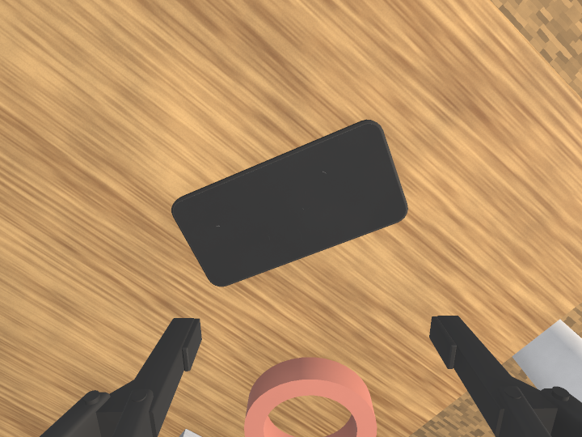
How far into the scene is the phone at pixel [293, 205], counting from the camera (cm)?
It's 24.3 cm away.
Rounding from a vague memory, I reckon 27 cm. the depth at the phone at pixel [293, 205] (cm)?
Maybe 24.3 cm.
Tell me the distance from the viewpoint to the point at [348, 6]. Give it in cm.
About 21 cm.
